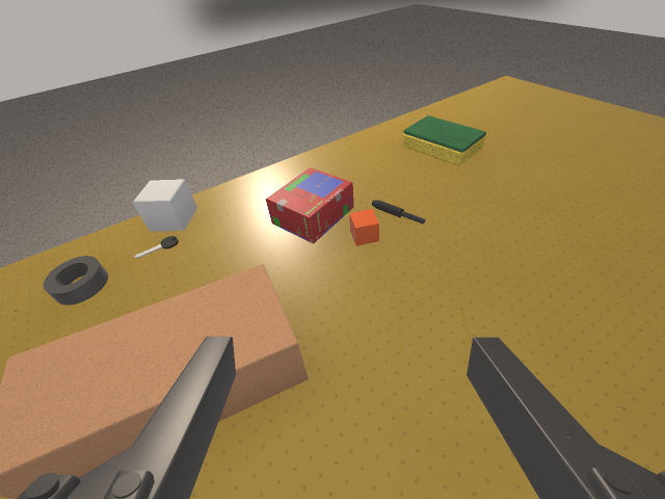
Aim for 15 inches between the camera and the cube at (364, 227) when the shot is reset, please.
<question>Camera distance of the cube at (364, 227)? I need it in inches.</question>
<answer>14.3 inches</answer>
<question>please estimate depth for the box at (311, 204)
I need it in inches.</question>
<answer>14.8 inches</answer>
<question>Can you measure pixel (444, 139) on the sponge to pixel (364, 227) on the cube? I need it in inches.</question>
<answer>8.6 inches</answer>
